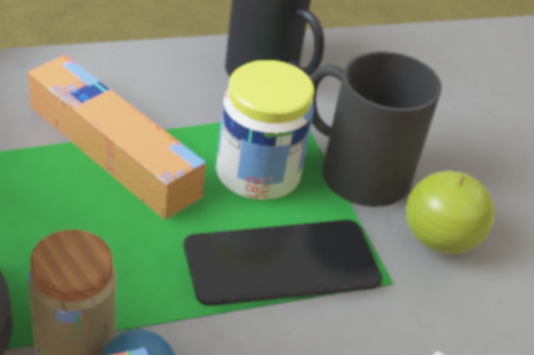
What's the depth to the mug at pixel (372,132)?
769 mm
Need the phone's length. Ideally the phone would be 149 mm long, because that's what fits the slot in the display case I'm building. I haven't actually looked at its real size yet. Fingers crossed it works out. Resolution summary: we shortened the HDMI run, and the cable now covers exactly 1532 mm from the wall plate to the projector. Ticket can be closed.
155 mm
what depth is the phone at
765 mm
